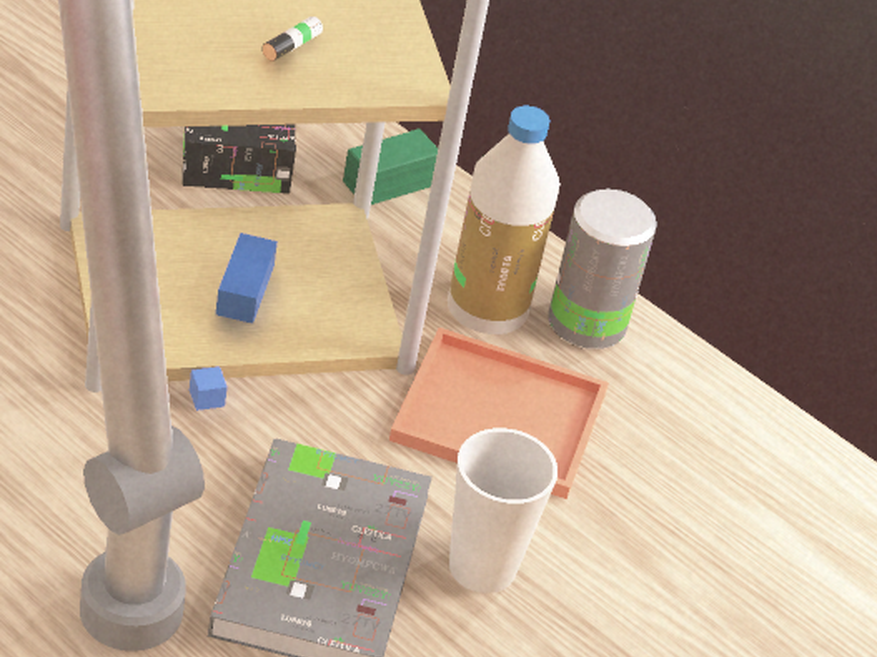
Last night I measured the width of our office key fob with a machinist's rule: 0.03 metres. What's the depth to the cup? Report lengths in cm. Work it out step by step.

Physical size ≈ 6.2 cm
Endpoints: (454, 493), (535, 527)
Apparent size = √((535 − 454)² + (527 − 493)²) = 88 px
Focal length ≈ 2280 px
Distance = focal length × physical size / apparent size = 2280 × 6.2 / 88 = 160.6 cm
